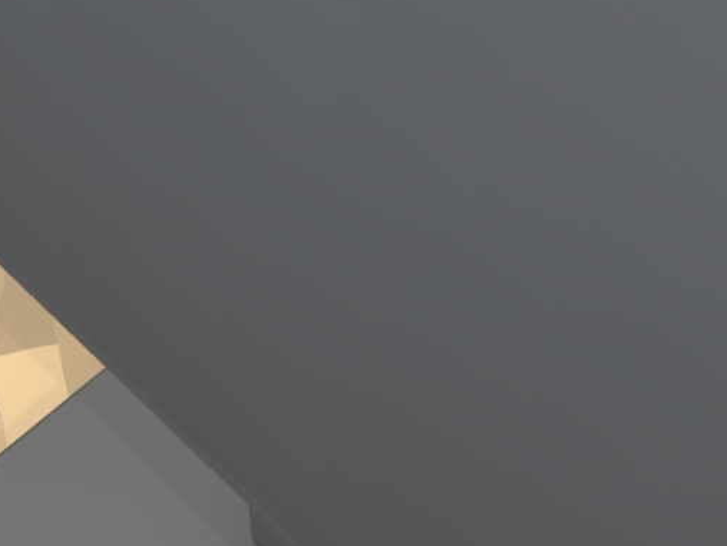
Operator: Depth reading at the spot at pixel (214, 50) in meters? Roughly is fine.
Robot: Approx. 0.22 meters
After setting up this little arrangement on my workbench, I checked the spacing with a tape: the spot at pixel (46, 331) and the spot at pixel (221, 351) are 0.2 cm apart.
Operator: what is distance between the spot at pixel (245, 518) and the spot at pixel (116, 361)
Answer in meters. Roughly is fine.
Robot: Approx. 0.09 meters
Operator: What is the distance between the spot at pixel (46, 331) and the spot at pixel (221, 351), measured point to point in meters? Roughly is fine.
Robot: I think there's been a mix-up: it looks like 0.2 meters, not 0.2 cm.
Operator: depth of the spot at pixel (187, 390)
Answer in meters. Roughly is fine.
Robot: Approx. 0.36 meters
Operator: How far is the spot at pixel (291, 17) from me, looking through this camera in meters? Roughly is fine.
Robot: Approx. 0.2 meters
